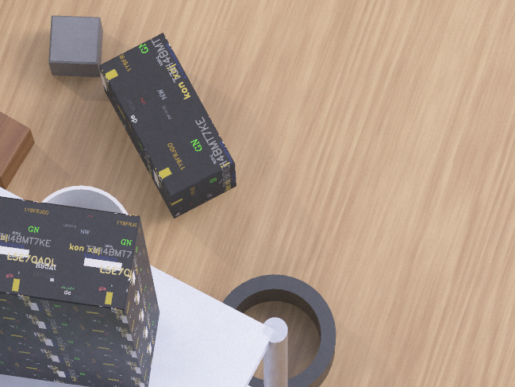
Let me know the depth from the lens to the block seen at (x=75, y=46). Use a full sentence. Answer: The camera is separated from the block seen at (x=75, y=46) by 2.46 meters.
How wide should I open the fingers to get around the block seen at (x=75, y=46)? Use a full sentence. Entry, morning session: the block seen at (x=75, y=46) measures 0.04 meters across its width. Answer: The width across the block seen at (x=75, y=46) works out to 0.04 meters.
